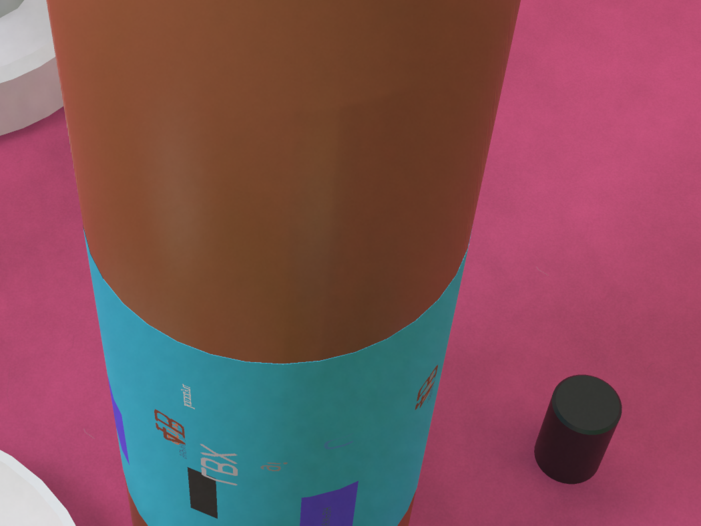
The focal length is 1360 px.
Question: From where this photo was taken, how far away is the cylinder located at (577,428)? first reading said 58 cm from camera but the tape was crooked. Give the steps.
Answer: Actual size ≈ 2.1 cm
Opposite edges: (545, 415), (609, 443)
Size in pixels = √((609 - 545)² + (443 - 415)²) = 70 px
Depth = focal length · actual size / size in pixels = 1360 · 2.1 / 70 = 40.8 cm
